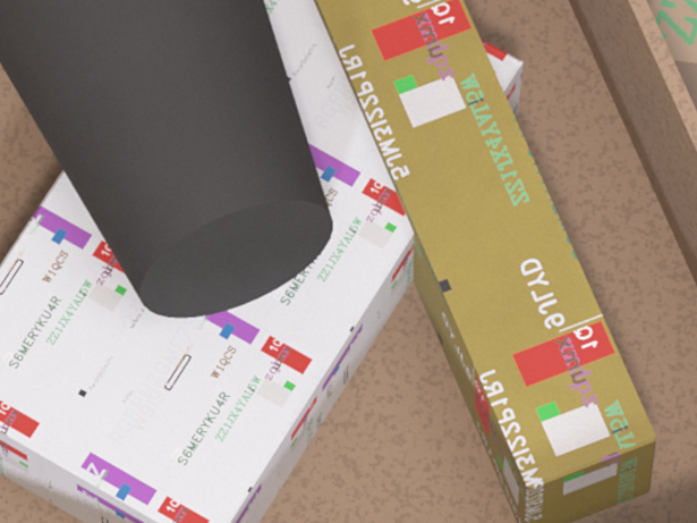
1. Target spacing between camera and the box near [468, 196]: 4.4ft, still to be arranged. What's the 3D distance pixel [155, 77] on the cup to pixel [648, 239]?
0.5ft
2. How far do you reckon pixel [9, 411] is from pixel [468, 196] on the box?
0.4ft
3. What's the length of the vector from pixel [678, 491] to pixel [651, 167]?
0.3ft
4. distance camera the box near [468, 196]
5.3ft
